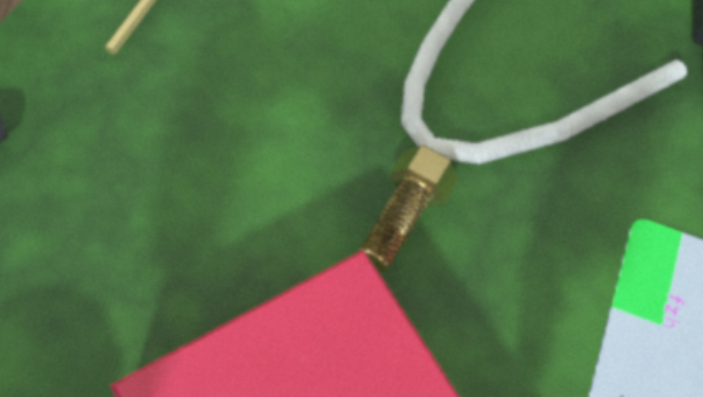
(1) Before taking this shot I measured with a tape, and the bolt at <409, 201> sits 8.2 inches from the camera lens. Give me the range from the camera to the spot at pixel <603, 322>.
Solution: Approximately 8.3 inches
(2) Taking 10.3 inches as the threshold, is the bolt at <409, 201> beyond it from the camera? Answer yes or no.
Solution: No
